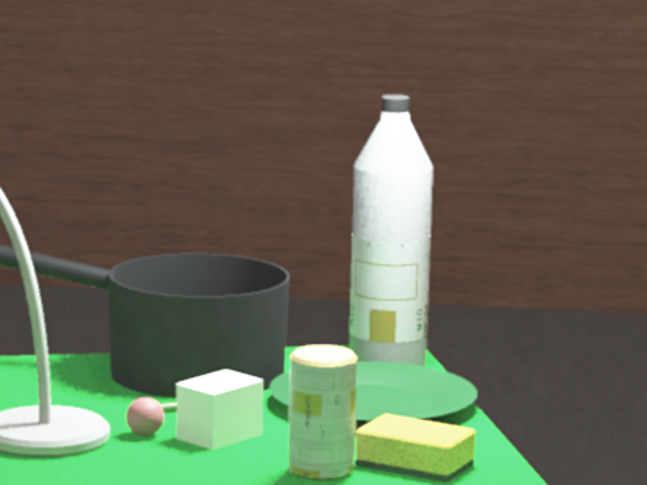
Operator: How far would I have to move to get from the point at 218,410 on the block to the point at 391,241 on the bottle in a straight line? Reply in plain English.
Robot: Roughly 0.35 m in a straight line.
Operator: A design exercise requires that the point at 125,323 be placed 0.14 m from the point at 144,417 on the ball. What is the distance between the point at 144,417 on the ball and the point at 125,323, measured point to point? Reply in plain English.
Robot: Roughly 0.2 m in a straight line.
